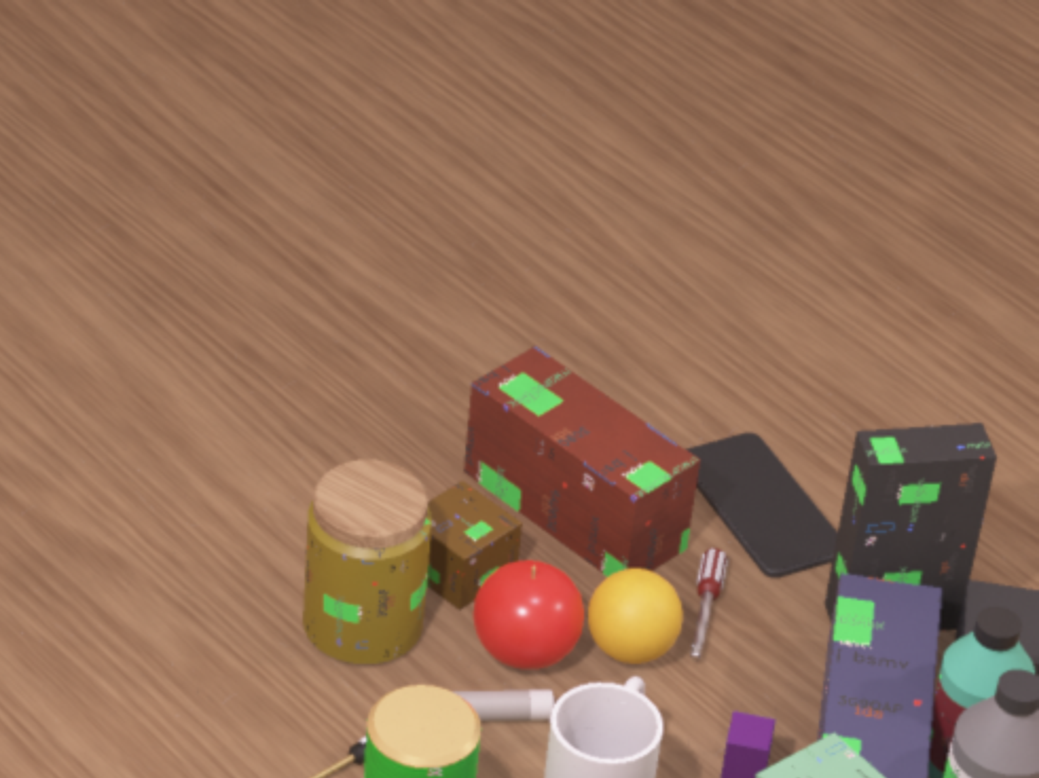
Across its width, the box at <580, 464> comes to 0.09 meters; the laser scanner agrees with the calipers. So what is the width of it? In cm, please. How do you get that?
Actual size ≈ 9.0 cm (from the question)
So the width is 9.0 cm.
